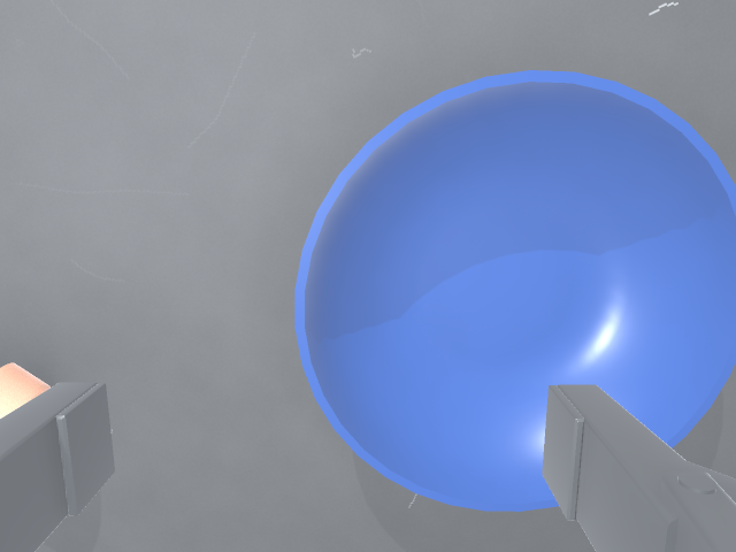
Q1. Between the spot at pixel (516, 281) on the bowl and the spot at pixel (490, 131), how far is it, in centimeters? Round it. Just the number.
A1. 6

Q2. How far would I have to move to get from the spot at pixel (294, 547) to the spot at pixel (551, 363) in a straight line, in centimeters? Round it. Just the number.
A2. 13

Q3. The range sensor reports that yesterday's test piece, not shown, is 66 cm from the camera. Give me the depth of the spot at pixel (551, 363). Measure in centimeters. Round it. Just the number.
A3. 20

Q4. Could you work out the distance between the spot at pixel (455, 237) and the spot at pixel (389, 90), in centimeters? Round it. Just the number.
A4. 6

